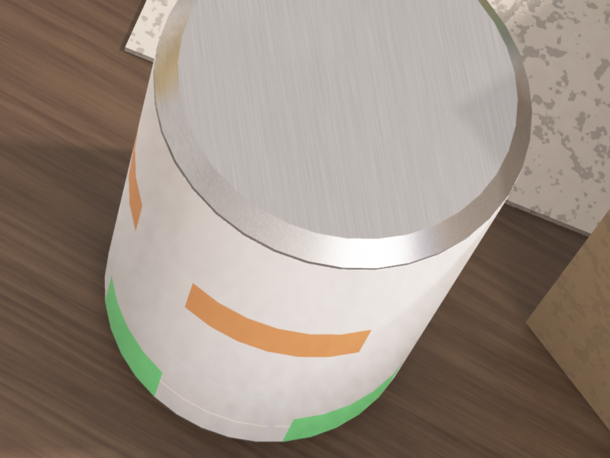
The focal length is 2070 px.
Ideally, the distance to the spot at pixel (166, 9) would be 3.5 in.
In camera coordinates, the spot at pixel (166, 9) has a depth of 20.4 in.
